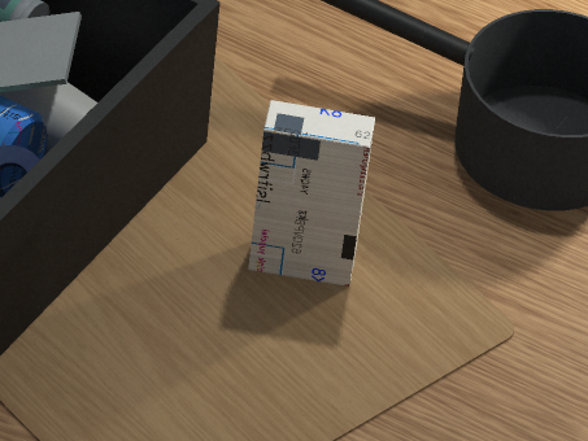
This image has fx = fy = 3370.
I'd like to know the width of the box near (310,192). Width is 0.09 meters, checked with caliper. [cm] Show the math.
Physical span ≈ 9.0 cm (your figure)
No estimate is needed, so the answer is 9.0 cm.
